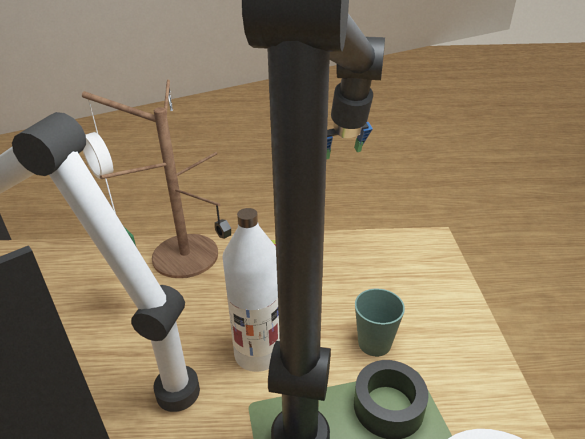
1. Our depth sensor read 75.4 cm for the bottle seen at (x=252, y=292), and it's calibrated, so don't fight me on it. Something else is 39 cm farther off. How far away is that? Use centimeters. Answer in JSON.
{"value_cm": 114.4}
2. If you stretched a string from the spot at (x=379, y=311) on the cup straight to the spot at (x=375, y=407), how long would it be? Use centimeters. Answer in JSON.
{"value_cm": 20.3}
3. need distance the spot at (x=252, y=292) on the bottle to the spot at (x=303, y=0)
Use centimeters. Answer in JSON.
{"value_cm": 49}
